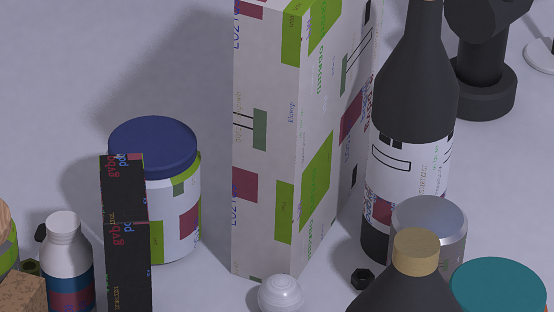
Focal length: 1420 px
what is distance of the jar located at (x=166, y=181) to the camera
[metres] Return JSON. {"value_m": 1.278}
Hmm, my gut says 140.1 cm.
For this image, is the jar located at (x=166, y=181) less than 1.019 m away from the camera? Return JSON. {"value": false}
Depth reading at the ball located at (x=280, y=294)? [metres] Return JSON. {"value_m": 1.261}
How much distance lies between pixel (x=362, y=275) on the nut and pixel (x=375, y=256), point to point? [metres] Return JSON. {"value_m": 0.028}
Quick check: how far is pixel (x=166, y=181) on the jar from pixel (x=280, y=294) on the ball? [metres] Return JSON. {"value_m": 0.144}
